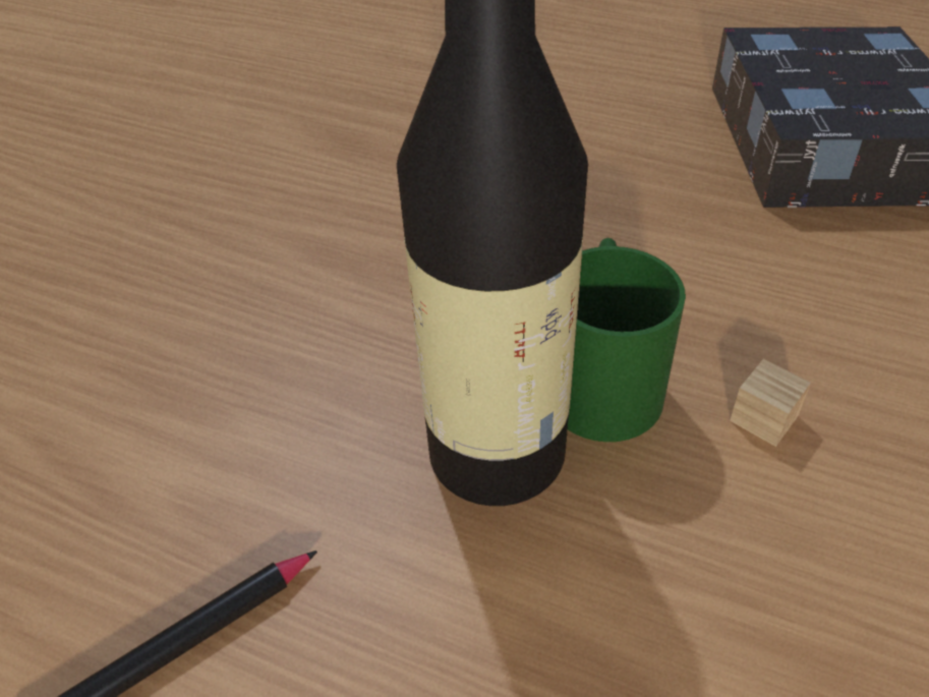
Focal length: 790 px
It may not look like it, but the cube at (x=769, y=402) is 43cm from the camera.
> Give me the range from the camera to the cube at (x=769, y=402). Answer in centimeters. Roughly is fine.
43cm
